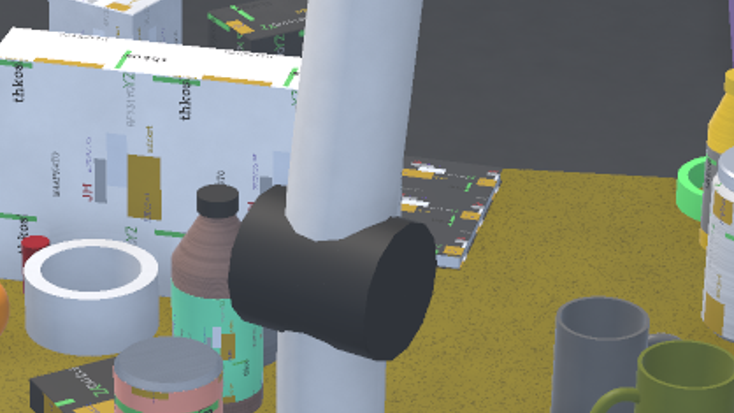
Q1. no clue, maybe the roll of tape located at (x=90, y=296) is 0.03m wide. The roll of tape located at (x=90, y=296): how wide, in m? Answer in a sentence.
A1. The true width of the roll of tape located at (x=90, y=296) is 0.1m.

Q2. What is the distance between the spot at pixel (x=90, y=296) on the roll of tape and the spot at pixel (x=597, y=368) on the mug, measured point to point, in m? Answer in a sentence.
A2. Going straight from the spot at pixel (x=90, y=296) on the roll of tape to the spot at pixel (x=597, y=368) on the mug covers 0.4m.

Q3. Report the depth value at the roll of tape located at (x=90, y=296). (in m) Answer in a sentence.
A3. The camera sees the roll of tape located at (x=90, y=296) at a depth of 2.28m.

